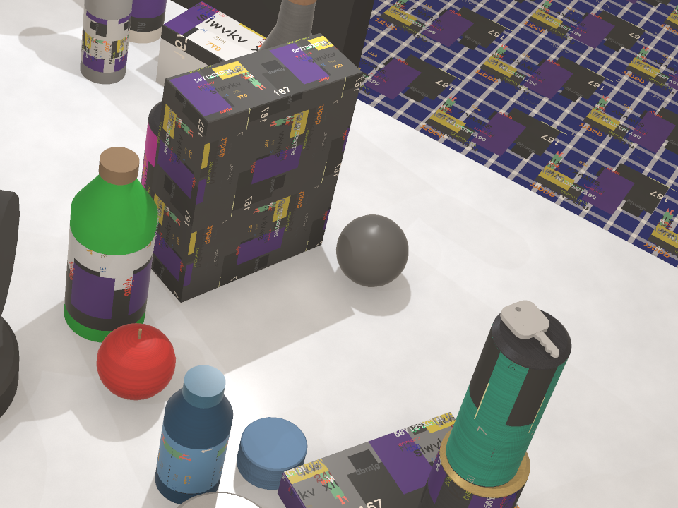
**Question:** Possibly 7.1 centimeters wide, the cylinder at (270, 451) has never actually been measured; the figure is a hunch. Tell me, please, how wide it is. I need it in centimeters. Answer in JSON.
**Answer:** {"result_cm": 5.2}

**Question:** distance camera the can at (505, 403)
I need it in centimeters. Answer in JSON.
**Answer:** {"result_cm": 87.9}

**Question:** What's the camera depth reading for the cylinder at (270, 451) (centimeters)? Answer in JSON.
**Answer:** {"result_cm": 107.5}

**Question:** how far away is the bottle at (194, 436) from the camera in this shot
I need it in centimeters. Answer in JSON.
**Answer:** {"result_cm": 99.6}

